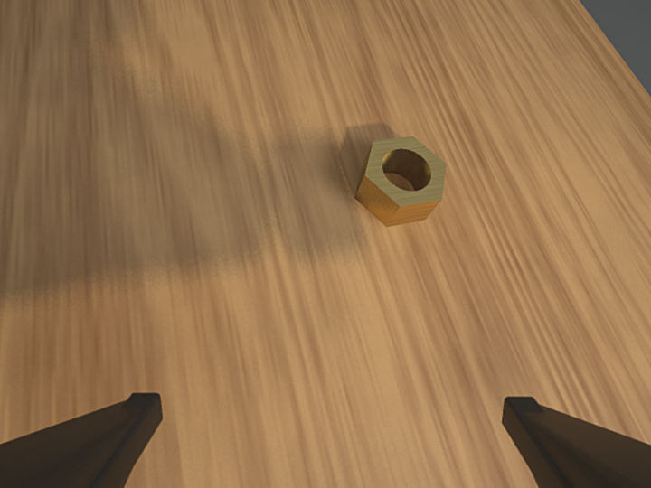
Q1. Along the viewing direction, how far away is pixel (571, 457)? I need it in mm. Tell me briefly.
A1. 64 mm or so.

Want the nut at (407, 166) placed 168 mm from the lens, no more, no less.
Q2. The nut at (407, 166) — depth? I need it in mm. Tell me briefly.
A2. Looks like 180 mm.

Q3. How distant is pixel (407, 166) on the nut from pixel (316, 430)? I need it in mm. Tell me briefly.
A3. I'd say 112 mm.

